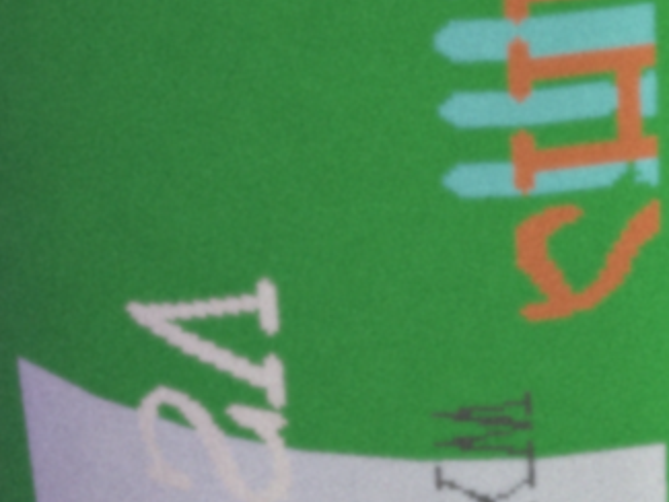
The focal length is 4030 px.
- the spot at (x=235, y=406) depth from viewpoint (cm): 26
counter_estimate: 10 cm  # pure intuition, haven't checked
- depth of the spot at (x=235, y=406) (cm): 26
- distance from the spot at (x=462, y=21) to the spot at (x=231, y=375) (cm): 3
